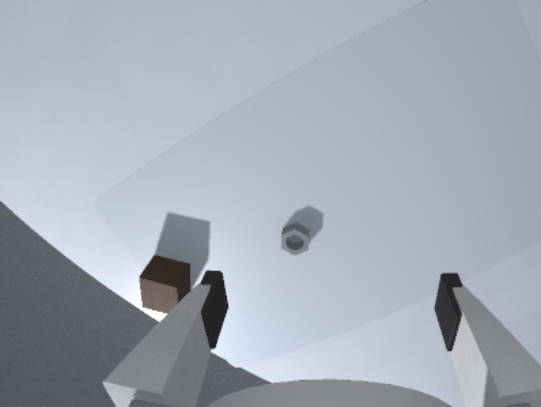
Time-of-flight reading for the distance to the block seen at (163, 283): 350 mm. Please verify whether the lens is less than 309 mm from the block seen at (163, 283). No
